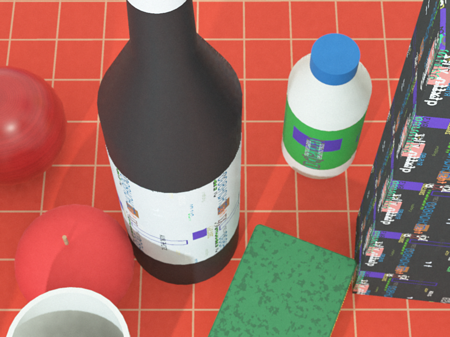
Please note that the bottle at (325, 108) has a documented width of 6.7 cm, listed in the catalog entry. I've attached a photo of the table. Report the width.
The stated value is 6.7 cm.

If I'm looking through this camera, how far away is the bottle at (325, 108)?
The depth is 78.1 cm.

